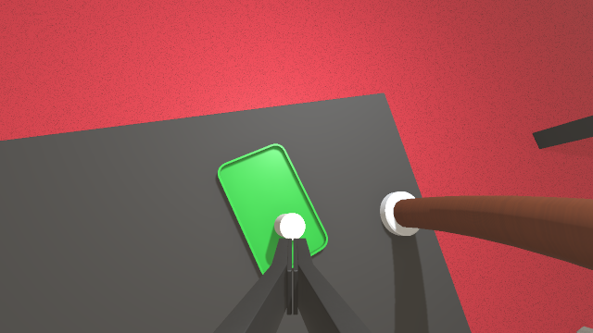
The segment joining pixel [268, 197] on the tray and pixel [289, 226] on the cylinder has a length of 82 mm.
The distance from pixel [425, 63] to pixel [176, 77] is 1631 mm.
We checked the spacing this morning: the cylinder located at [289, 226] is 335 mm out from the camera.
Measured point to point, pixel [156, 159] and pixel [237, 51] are 1048 mm apart.
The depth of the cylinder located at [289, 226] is 335 mm.
